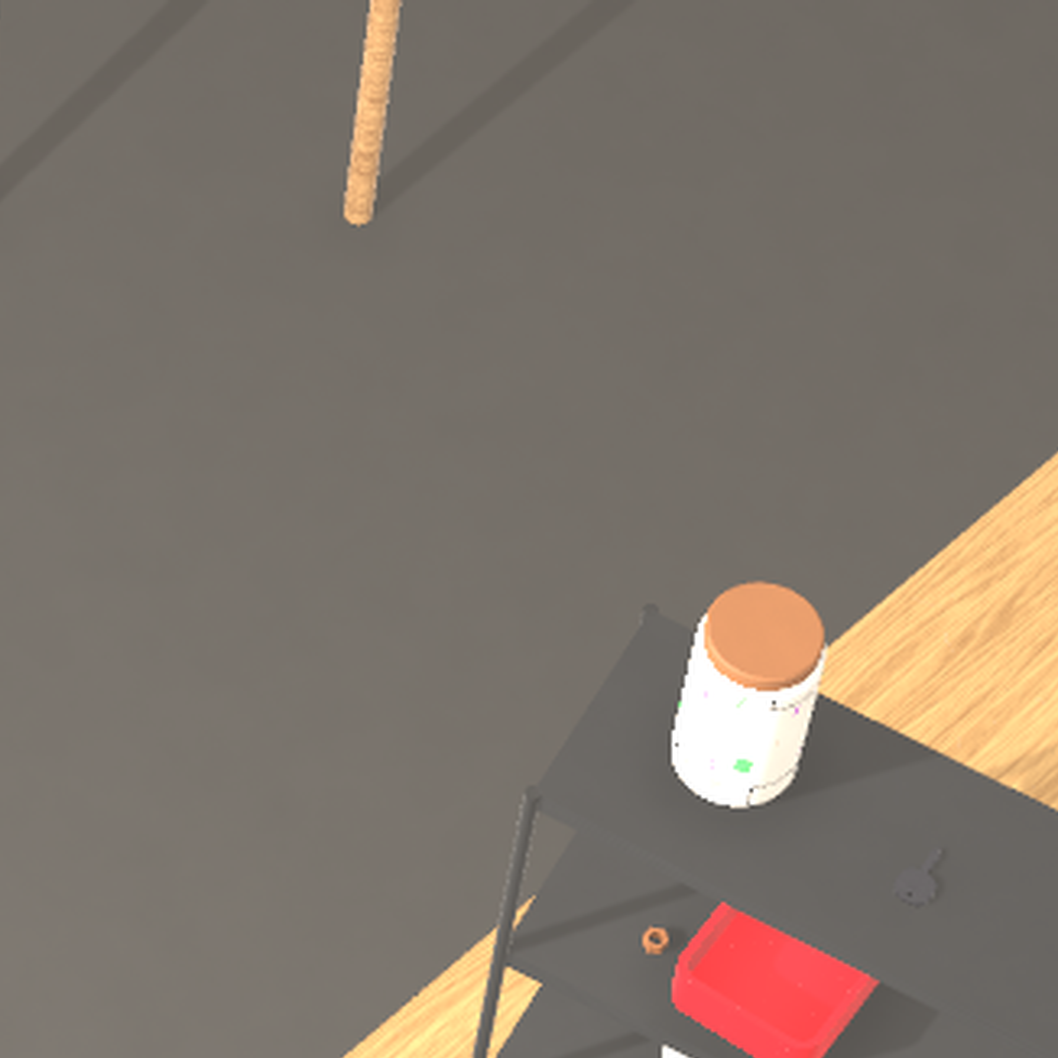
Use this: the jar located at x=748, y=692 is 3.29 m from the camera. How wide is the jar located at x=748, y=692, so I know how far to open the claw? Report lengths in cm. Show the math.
Distance from the camera ≈ 329.0 cm (given)
Opposite edges: (685, 678), (808, 709)
Size in pixels = √((808 − 685)² + (709 − 678)²) = 127 px
Focal length ≈ 5490 px
True size = distance from the camera × size in pixels ÷ focal length = 329.0 × 127 ÷ 5490 = 7.6 cm
